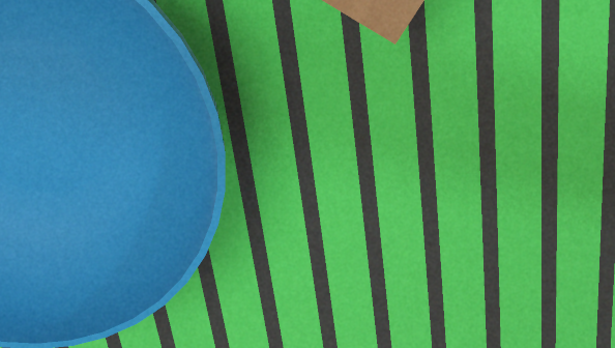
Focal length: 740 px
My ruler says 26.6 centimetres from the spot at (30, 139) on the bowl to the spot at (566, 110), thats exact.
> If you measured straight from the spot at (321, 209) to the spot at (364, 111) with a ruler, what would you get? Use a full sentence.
The spot at (321, 209) and the spot at (364, 111) are 5.9 centimetres apart.
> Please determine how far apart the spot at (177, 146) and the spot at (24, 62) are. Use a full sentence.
In the real scene, the spot at (177, 146) and the spot at (24, 62) are separated by 8.3 centimetres, point to point.
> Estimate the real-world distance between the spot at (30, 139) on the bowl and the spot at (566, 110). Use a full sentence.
Going straight from the spot at (30, 139) on the bowl to the spot at (566, 110) covers 26.6 centimetres.
